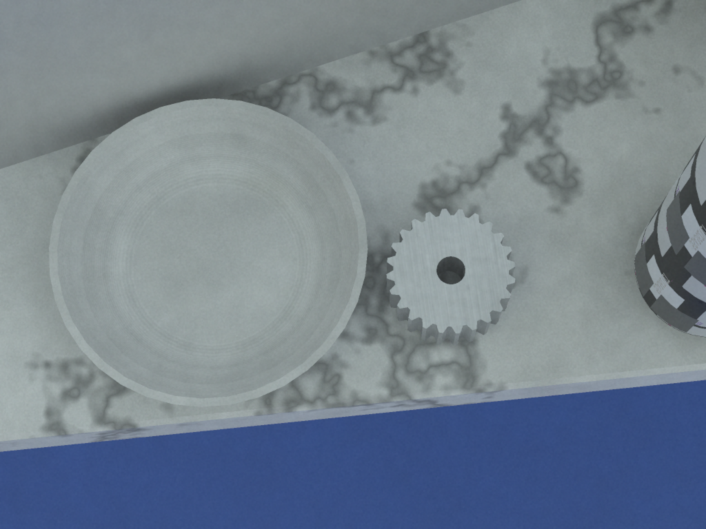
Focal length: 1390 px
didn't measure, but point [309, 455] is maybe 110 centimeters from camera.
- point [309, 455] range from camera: 137.6 centimeters.
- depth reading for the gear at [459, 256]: 50.3 centimeters.
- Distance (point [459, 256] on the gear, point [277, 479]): 90.1 centimeters.
